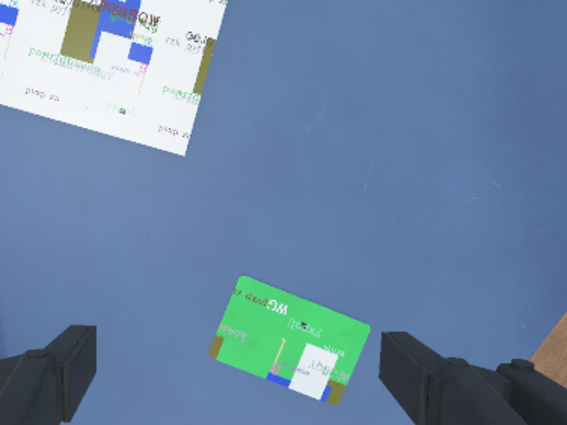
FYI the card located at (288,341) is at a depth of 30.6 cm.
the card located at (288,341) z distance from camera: 30.6 cm
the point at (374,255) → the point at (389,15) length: 14.1 cm
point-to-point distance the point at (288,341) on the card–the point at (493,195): 15.1 cm
